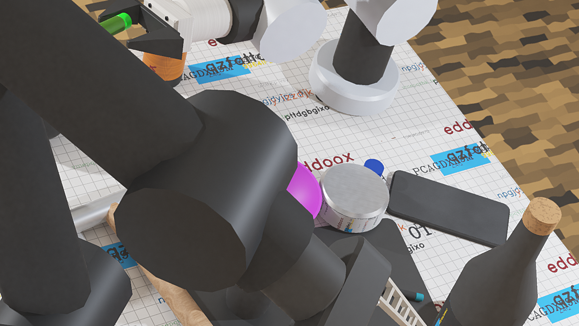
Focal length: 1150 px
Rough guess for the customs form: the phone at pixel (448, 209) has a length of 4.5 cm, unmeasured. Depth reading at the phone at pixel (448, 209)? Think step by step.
Physical span: about 15.0 cm
Endpoints: (389, 190), (507, 228)
Span in pixels = sqrt((507 - 389)^2 + (228 - 190)^2) = 124 px
Depth = focal length * physical span / span in pixels = 1150 * 15.0 / 124 = 139.1 cm
